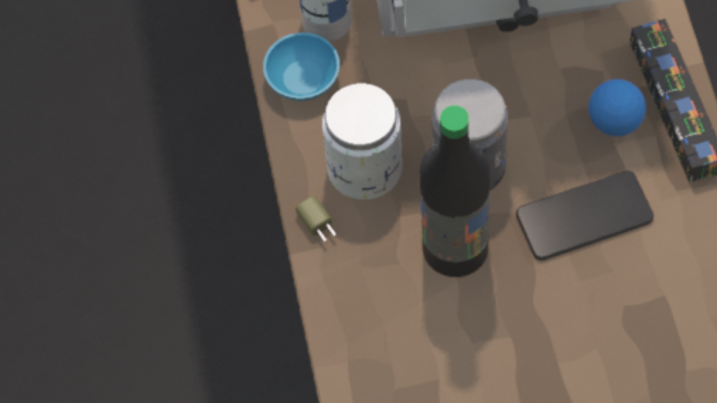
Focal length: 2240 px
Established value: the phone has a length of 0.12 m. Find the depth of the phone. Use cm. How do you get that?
Real span ≈ 12.0 cm (as stated)
Opposite edges: (524, 235), (643, 195)
Span in the image = √((643 − 524)² + (235 − 195)²) = 126 px
Depth = focal length × real span ÷ span in the image = 2240 × 12.0 ÷ 126 = 213.3 cm
